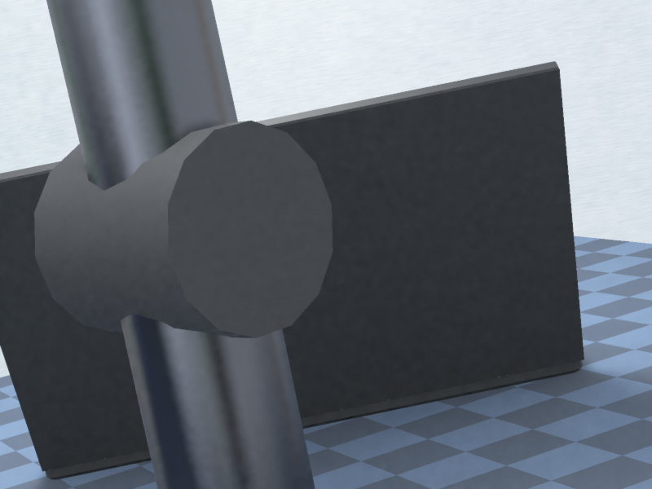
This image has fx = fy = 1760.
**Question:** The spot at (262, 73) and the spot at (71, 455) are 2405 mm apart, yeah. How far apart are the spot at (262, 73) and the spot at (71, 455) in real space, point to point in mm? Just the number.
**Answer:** 2405

